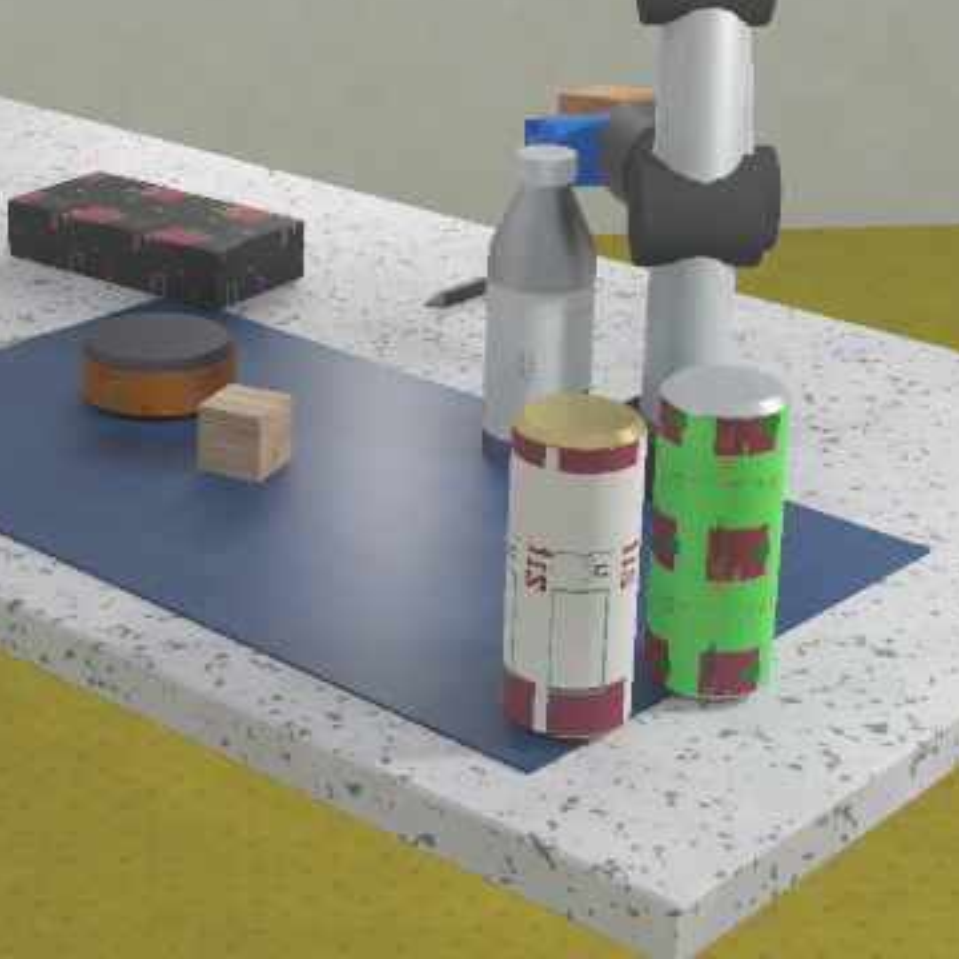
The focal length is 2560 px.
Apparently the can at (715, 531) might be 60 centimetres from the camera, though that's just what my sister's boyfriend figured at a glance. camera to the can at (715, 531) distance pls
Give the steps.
Actual size ~ 14.0 cm
Endpoints: (706, 702), (727, 367)
Size in pixels = sqrt((727 - 706)**2 + (702 - 367)**2) = 336 px
Distance = focal length * actual size / size in pixels = 2560 * 14.0 / 336 = 106.7 cm
